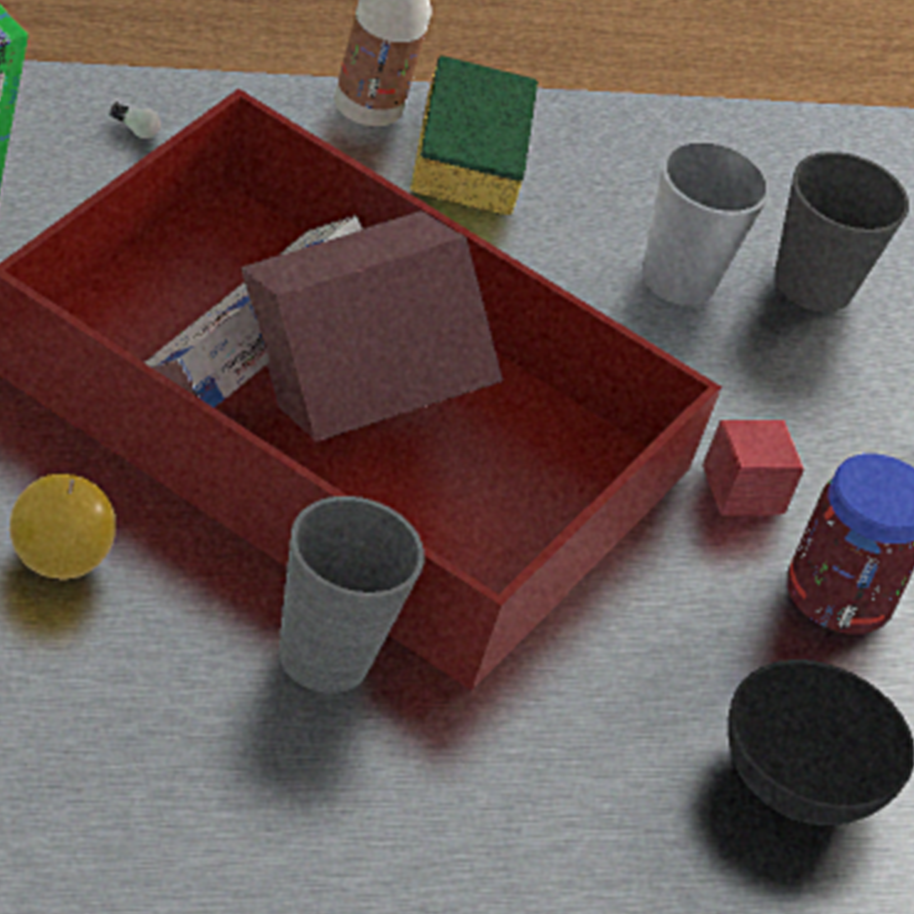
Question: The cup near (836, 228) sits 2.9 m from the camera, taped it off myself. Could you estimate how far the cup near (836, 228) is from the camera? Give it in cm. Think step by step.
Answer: Depth = 290.0 cm (as stated)
So the depth is 290.0 cm.
